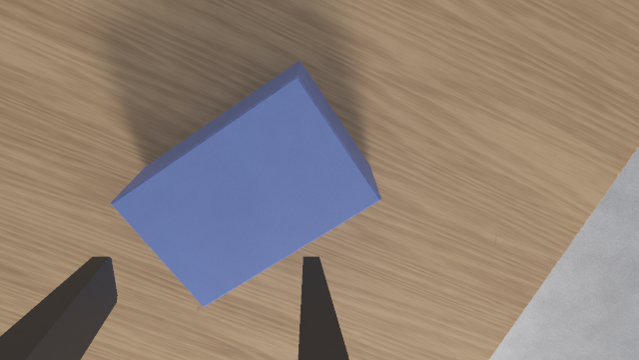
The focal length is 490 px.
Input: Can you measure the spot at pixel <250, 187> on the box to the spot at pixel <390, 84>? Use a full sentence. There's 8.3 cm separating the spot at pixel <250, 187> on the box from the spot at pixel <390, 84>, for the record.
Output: The Euclidean distance from the spot at pixel <250, 187> on the box to the spot at pixel <390, 84> measures 8.3 cm.
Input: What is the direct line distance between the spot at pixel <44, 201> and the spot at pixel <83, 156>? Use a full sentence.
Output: The spot at pixel <44, 201> and the spot at pixel <83, 156> are 3.3 cm apart.
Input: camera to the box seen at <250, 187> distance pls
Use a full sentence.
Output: In camera coordinates, the box seen at <250, 187> has a depth of 19.7 cm.
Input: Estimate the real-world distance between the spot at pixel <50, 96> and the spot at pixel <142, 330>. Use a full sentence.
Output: The 3D distance between the spot at pixel <50, 96> and the spot at pixel <142, 330> comes to 13.3 cm.
